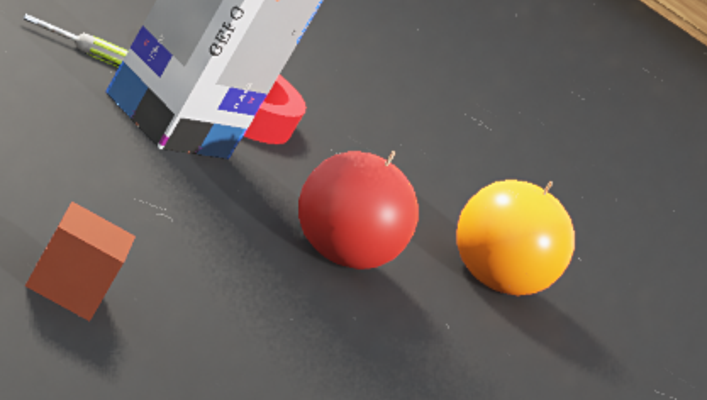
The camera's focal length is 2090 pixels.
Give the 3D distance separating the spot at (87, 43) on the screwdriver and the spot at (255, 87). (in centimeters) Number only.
13
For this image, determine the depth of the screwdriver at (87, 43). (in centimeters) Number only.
146
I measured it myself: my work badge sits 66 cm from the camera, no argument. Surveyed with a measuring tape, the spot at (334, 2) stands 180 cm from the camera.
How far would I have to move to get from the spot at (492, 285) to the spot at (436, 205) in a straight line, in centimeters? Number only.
12
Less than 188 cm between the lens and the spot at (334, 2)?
yes
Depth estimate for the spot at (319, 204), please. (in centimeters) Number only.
125
